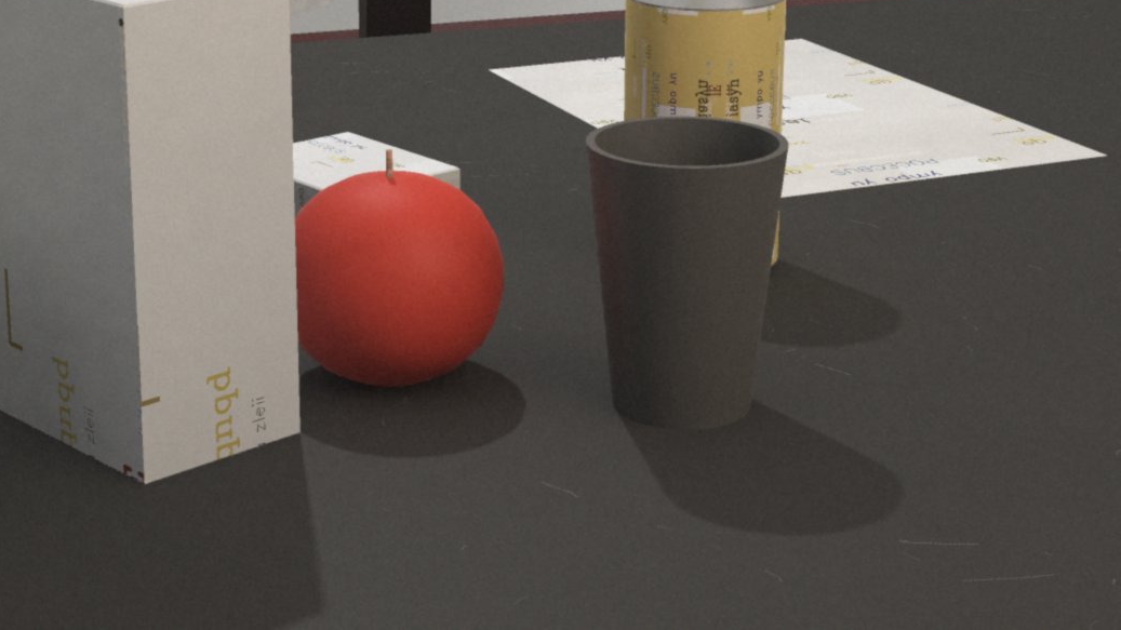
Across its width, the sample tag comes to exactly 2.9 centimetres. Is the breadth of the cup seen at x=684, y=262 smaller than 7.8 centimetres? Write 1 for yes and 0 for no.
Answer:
1
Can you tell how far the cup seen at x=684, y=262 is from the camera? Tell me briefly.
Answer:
76.8 centimetres.
